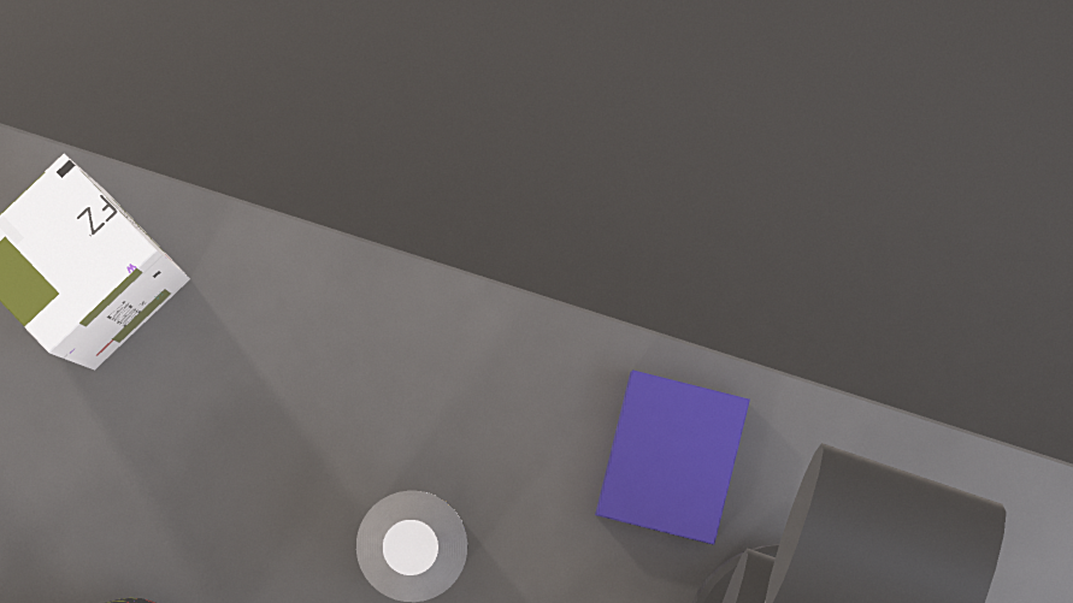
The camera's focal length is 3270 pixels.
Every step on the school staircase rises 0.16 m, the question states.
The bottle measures 0.06 m across.
